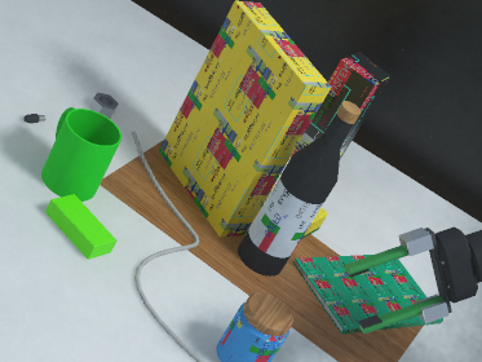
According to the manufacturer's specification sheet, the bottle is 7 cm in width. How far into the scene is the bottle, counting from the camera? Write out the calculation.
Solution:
True span: about 7.0 cm (as stated)
Opposite edges: (282, 174), (324, 199)
Apparent span = sqrt((324 - 282)^2 + (199 - 174)^2) = 49 px
Focal length: about 1230 px
Distance from the camera = focal length * true span / apparent span = 1230 * 7.0 / 49 = 175.7 cm
